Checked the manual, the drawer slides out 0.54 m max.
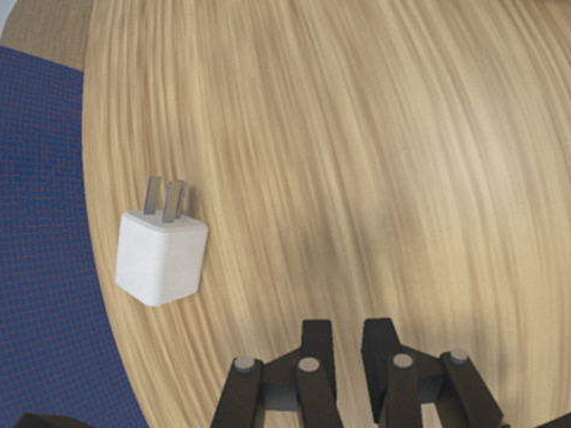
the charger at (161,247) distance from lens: 0.112 m
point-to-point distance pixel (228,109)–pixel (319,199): 0.061 m
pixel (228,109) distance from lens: 0.136 m
